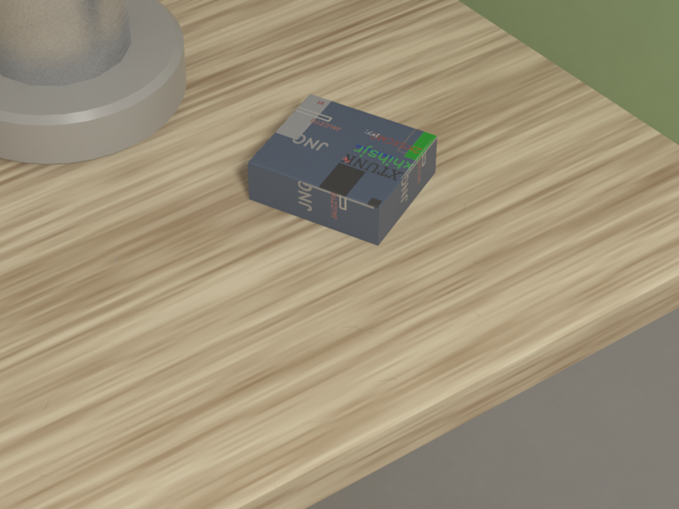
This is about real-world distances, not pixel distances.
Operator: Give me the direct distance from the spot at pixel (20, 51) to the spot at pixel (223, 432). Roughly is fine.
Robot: Roughly 10in
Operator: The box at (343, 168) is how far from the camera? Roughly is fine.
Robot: Roughly 36in
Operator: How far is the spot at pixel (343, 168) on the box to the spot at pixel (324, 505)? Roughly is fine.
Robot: Roughly 37in
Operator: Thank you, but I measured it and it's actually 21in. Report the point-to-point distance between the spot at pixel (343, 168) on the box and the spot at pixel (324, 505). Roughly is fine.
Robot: 21in
